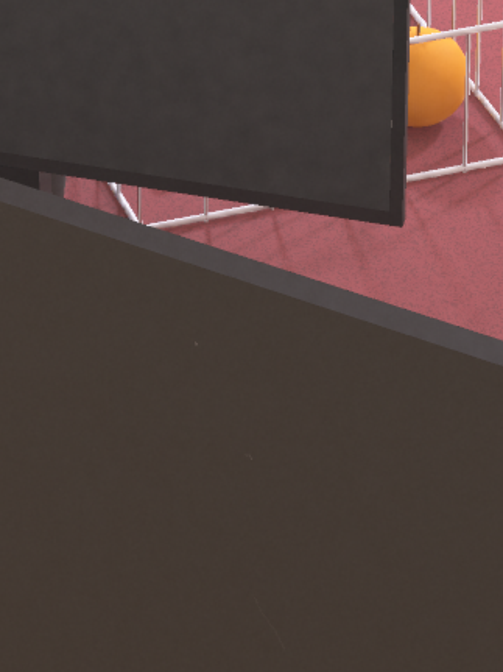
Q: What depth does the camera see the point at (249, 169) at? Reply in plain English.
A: About 8.7 ft.
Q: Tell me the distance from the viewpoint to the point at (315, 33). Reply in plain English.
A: The point at (315, 33) sits about 8.4 ft away.
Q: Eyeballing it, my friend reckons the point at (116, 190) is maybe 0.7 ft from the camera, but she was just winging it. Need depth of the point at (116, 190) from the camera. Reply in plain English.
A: Around 9.6 ft.
